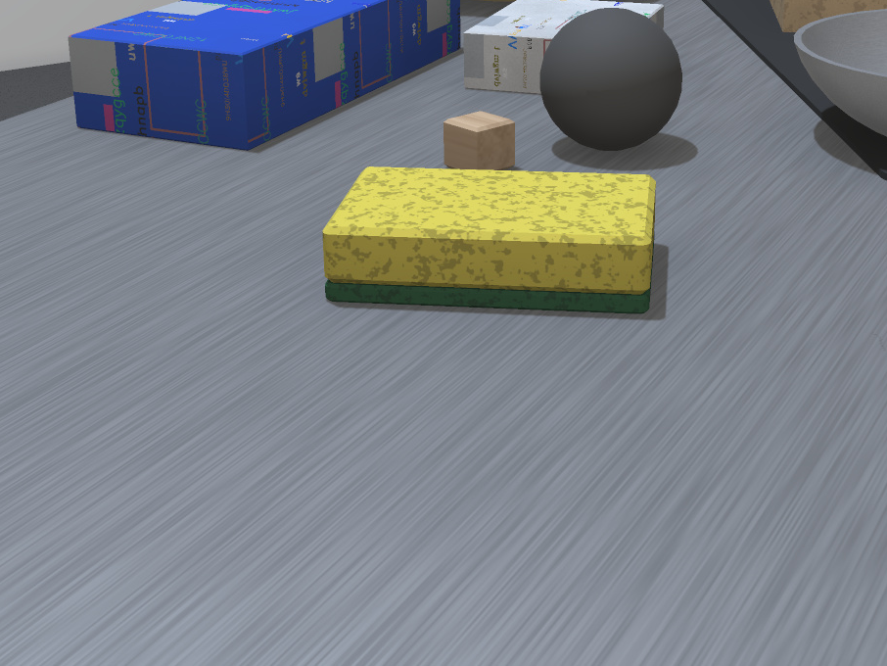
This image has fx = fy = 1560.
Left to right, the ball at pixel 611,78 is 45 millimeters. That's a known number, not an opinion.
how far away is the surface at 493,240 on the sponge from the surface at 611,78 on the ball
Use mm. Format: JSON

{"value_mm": 123}

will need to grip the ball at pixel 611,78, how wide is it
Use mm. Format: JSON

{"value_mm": 45}

